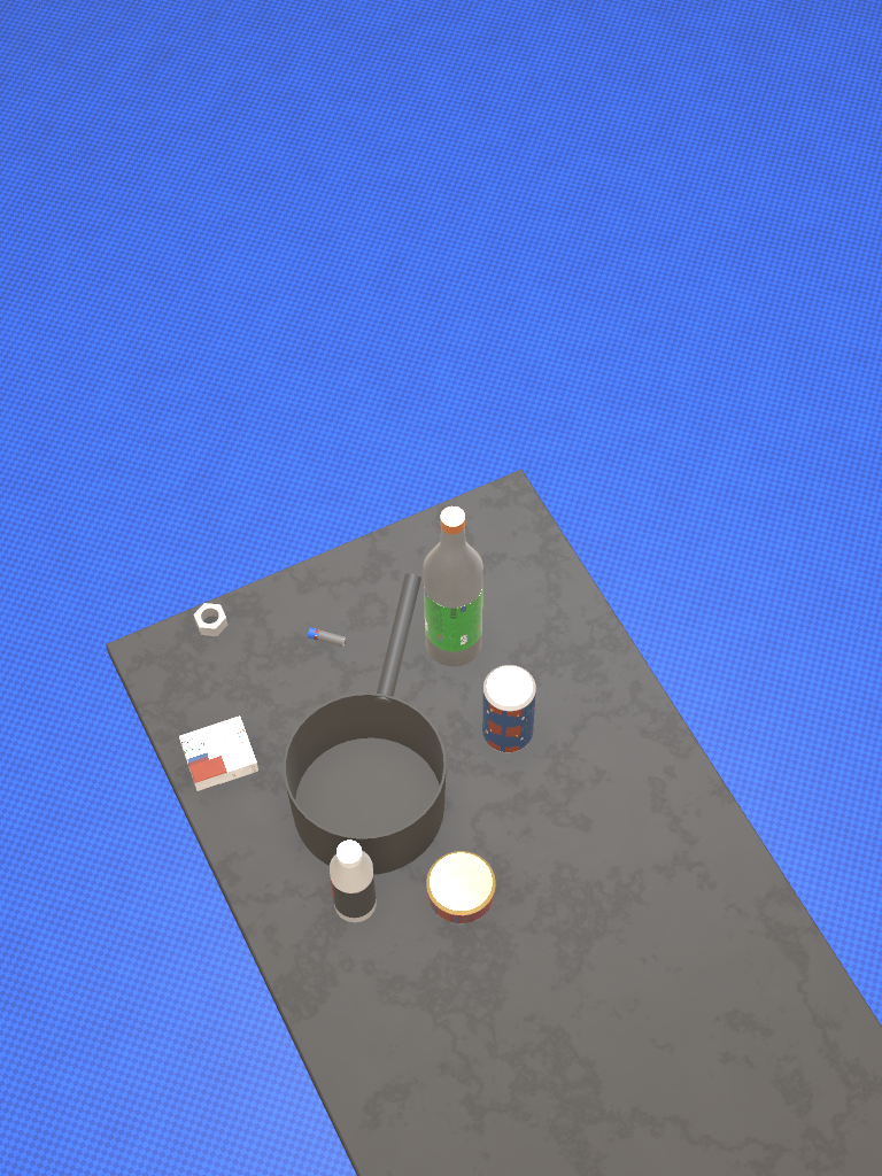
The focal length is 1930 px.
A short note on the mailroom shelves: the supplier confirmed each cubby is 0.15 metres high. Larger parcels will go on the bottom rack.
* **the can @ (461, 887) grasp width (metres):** 0.08
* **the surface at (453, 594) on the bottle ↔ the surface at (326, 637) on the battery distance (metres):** 0.24
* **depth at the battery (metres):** 2.58
